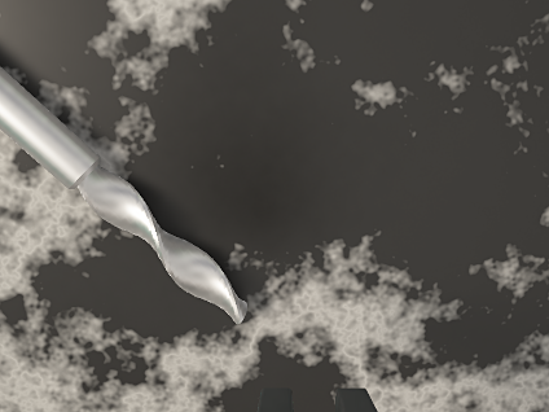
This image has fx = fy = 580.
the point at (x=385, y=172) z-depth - 0.17 meters.
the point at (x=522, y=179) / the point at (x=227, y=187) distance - 0.09 meters.
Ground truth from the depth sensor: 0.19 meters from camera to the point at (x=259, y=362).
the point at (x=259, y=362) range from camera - 0.19 meters.
